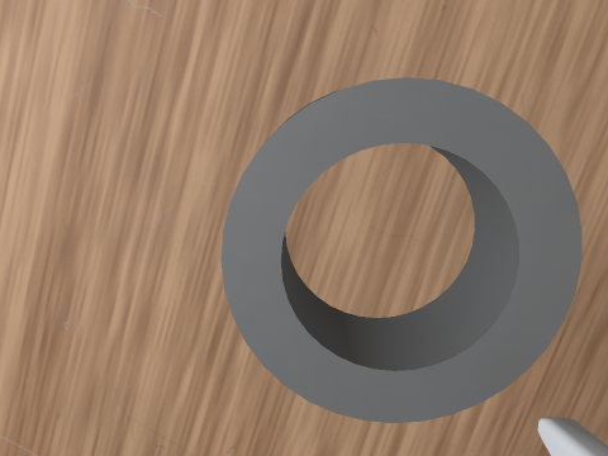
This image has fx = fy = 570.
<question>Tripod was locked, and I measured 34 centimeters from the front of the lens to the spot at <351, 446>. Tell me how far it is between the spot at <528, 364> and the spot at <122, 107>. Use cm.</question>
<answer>23.5</answer>
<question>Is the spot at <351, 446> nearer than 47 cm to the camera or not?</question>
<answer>yes</answer>
